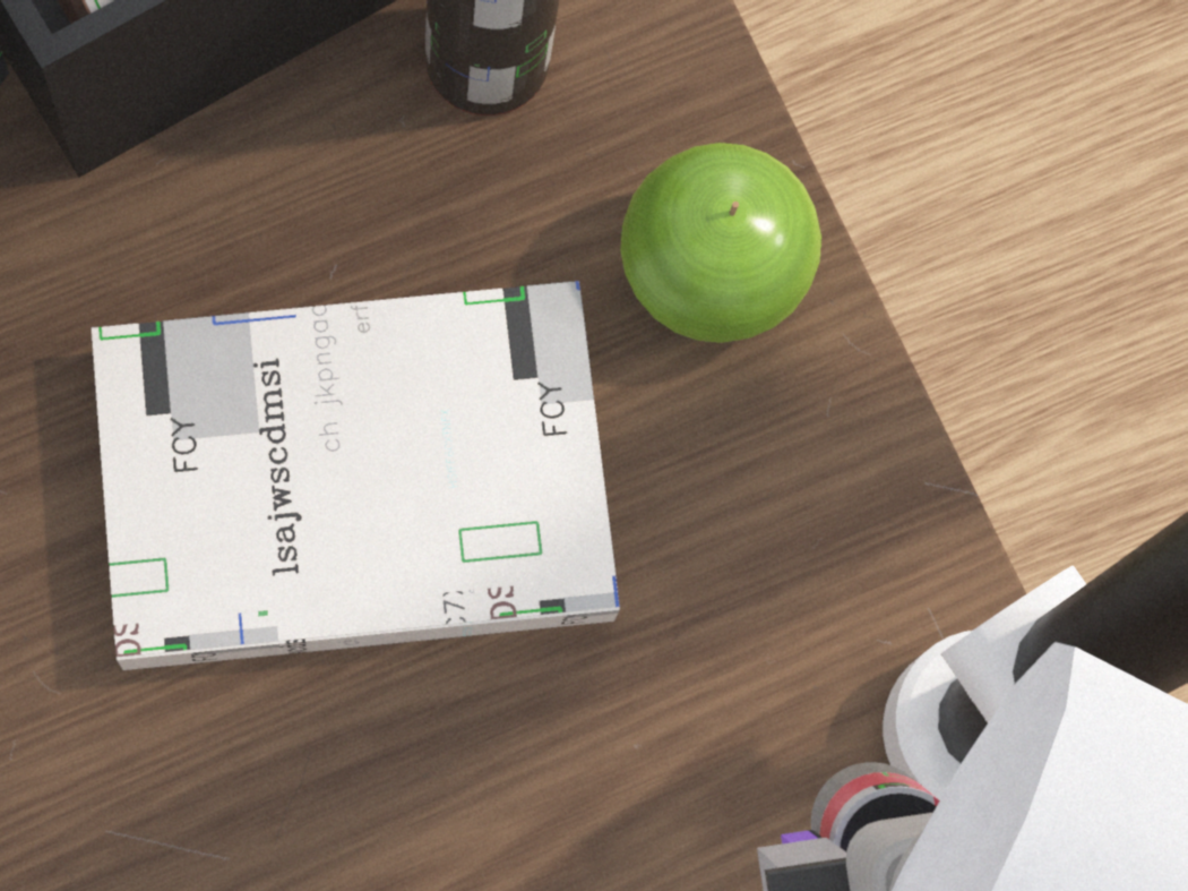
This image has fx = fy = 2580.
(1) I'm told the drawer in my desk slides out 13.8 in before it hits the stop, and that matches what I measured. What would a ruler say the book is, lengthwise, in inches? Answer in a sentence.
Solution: The true length of the book, not its pixel size, is 7.8 in.
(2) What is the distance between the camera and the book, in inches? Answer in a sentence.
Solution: The book has a depth from the camera of 40.5 in.
